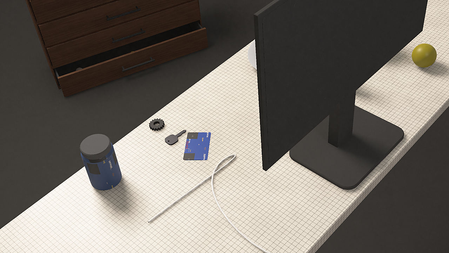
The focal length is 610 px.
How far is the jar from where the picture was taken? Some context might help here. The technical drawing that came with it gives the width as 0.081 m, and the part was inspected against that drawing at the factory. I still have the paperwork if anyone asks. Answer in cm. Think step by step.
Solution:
Physical size = 8.1 cm (given)
Opposite edges: (85, 166), (116, 157)
Apparent size = sqrt((116 - 85)^2 + (166 - 157)^2) = 32 px
Depth = focal length * physical size / apparent size = 610 * 8.1 / 32 = 154.4 cm
